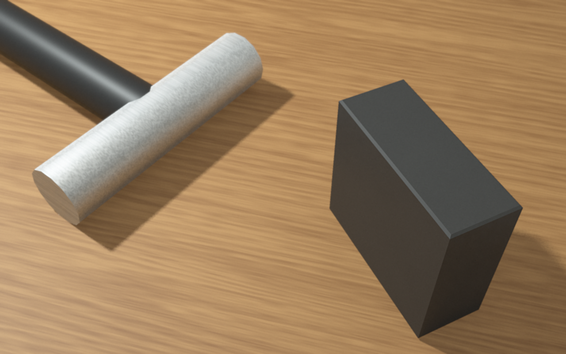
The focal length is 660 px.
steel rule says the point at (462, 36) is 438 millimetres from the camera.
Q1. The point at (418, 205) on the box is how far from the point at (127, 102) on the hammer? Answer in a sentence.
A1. I get 174 millimetres.

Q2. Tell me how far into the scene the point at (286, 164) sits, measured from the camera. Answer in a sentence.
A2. It's 362 millimetres away.

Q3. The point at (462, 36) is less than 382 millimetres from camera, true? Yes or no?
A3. no

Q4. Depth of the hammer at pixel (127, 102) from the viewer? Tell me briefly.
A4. 351 millimetres.

